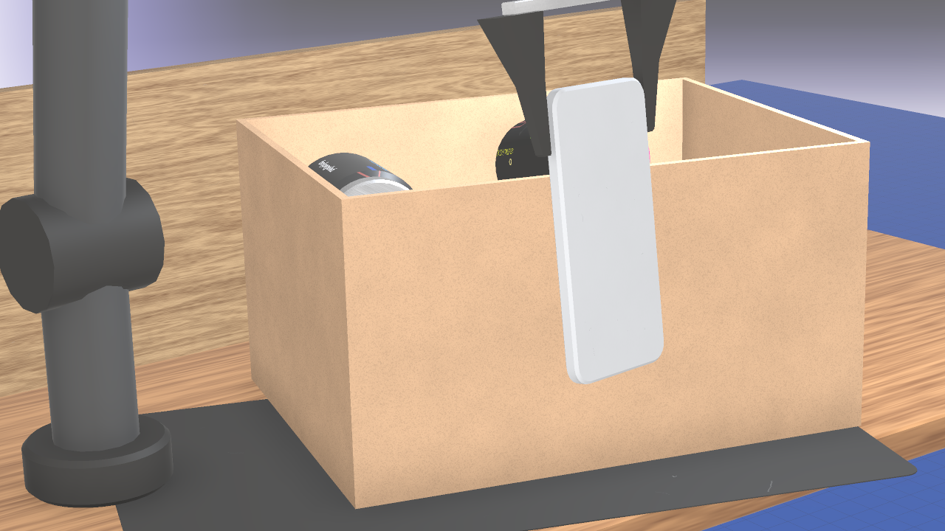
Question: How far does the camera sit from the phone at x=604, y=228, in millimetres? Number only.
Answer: 923

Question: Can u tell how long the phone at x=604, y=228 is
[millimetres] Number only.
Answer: 143

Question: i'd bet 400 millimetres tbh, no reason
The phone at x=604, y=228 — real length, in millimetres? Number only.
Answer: 143

